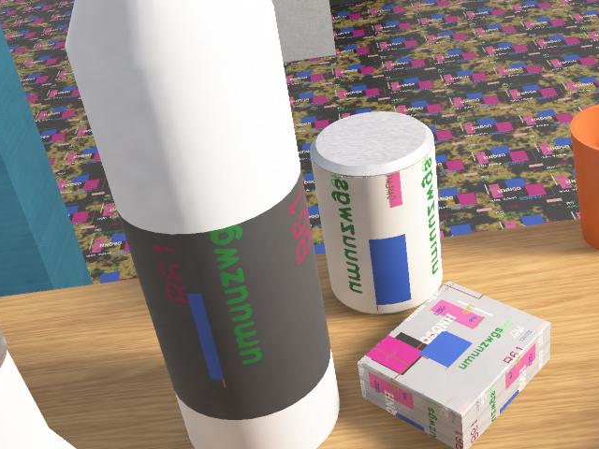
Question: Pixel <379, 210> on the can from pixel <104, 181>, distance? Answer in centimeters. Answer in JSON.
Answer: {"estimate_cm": 186.9}

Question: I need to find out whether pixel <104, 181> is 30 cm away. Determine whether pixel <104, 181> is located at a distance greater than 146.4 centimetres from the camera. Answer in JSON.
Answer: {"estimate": true}

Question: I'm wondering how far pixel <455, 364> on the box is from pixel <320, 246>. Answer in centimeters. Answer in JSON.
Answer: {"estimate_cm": 142.9}

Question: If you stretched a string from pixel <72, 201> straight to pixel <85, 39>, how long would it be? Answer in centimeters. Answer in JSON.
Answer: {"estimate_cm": 194.1}

